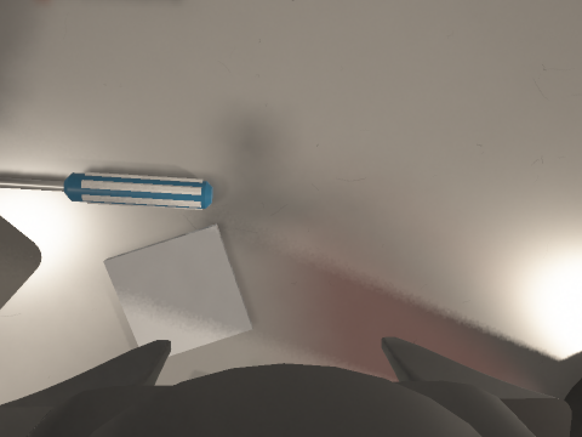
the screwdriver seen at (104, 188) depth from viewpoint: 8 in
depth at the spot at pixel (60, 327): 9 in
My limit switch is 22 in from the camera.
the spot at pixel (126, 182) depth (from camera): 8 in
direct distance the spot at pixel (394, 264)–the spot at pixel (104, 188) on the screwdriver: 7 in
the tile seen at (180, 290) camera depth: 9 in
